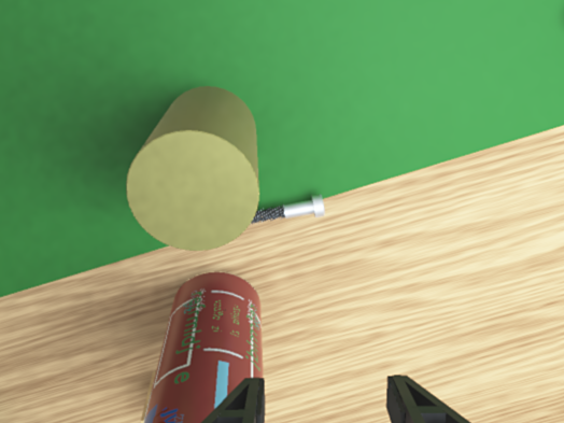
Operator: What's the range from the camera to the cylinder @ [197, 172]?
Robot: about 16.1 centimetres
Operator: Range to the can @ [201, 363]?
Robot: about 20.3 centimetres
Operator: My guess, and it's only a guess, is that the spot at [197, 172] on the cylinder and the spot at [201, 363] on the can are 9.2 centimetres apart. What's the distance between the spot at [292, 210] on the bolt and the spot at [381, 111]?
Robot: about 7 centimetres
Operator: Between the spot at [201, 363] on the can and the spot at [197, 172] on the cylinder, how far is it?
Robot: about 9.1 centimetres
